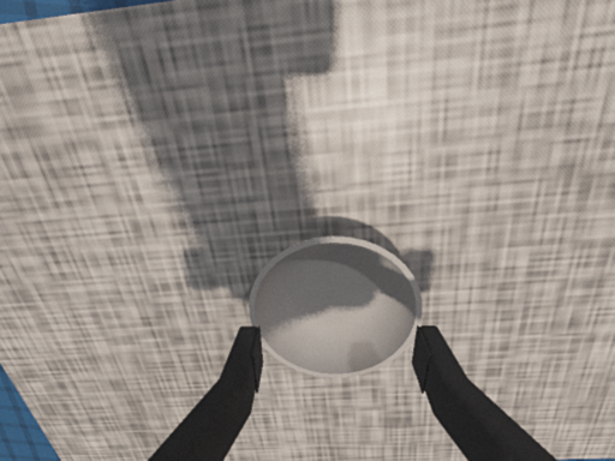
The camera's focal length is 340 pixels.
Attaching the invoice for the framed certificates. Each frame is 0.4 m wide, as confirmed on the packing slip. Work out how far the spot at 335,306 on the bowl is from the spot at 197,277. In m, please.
0.08 m
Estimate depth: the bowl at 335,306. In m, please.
0.2 m
